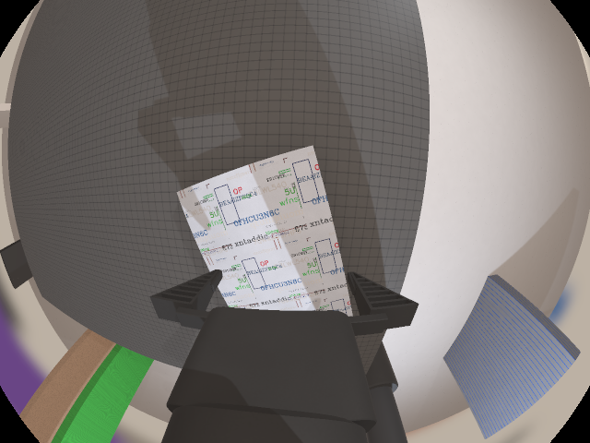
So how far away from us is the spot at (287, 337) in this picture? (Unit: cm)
8.6 centimetres.
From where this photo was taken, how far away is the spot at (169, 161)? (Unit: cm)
17.8 centimetres.
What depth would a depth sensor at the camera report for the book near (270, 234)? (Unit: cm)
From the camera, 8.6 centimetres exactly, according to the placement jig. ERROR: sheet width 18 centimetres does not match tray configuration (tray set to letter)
8.6 centimetres.
